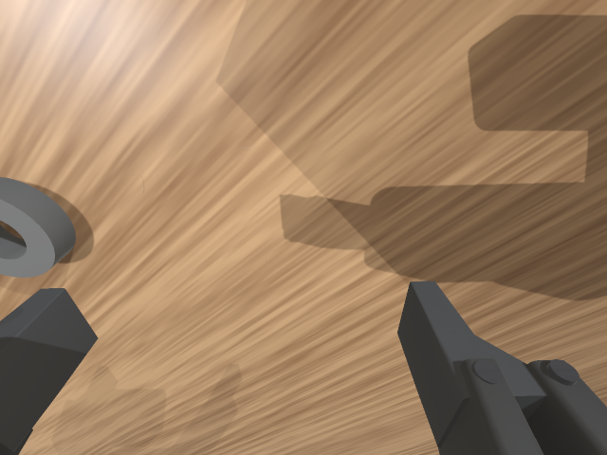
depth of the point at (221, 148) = 15.6 cm.
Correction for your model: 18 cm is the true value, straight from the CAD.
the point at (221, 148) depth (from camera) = 18 cm.
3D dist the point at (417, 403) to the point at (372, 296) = 22.1 cm.
